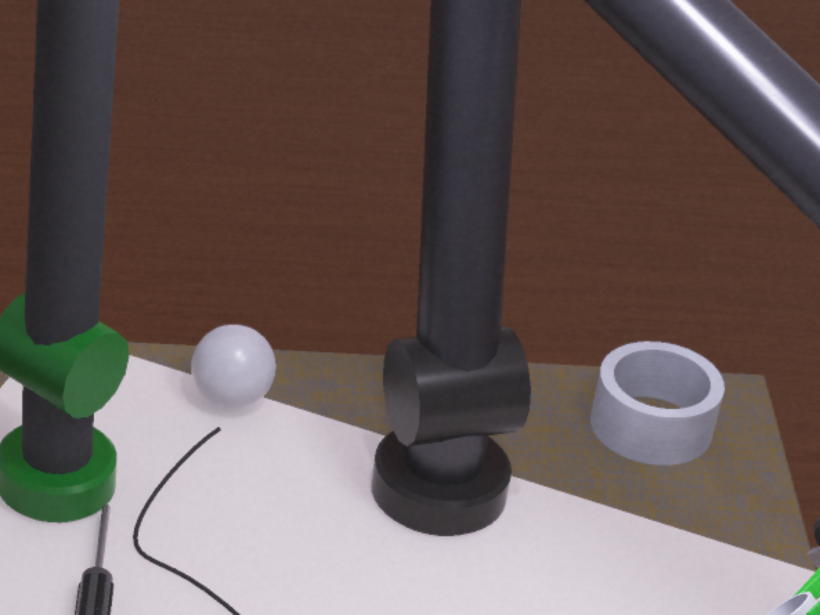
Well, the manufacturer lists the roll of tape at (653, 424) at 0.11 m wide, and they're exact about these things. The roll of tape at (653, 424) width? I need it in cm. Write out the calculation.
Physical size = 11.0 cm, as given
Answer: 11.0 cm
